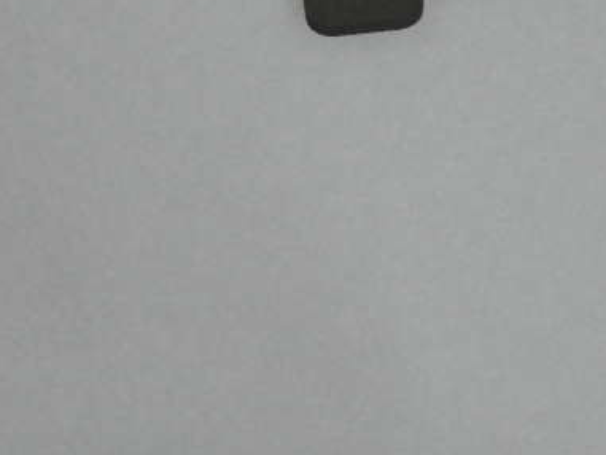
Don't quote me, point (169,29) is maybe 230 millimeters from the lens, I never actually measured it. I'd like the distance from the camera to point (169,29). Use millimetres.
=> 153
